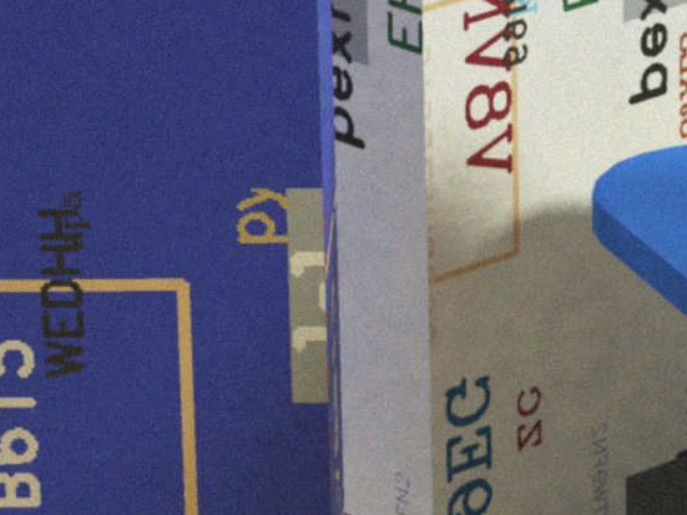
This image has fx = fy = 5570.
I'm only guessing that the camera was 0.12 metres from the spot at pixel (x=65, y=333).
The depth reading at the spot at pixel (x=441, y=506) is 0.876 metres.
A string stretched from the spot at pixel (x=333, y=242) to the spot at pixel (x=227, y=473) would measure 0.04 metres.
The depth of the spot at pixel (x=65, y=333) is 0.813 metres.
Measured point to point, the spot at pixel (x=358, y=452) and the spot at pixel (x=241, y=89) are 0.104 metres apart.
